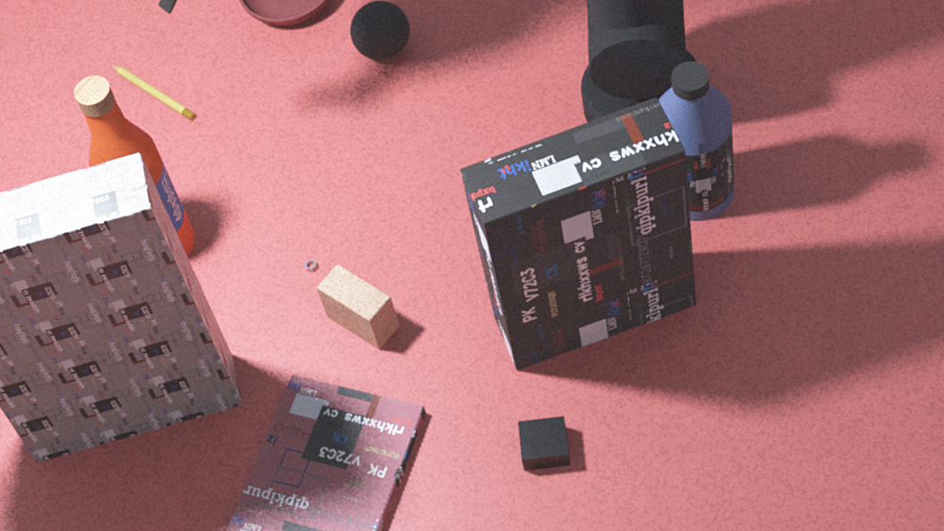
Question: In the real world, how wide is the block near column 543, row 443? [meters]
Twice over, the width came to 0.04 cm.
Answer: Roughly 0.04m. The 0.04 cm figure must have the wrong number or unit.

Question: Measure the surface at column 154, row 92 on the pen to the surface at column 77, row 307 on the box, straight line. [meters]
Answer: 0.42m

